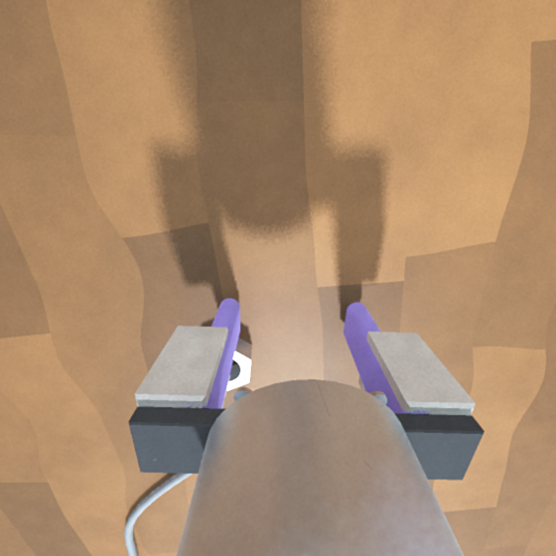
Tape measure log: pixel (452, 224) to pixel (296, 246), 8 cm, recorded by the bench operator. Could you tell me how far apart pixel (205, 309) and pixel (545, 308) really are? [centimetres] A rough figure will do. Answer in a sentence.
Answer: In the real scene, pixel (205, 309) and pixel (545, 308) are separated by 20 cm, point to point.
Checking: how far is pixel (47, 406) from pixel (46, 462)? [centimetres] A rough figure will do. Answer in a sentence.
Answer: The distance from pixel (47, 406) to pixel (46, 462) is 5 cm.
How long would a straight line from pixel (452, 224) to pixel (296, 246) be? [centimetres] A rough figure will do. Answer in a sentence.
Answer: In the real scene, pixel (452, 224) and pixel (296, 246) are separated by 8 cm, point to point.
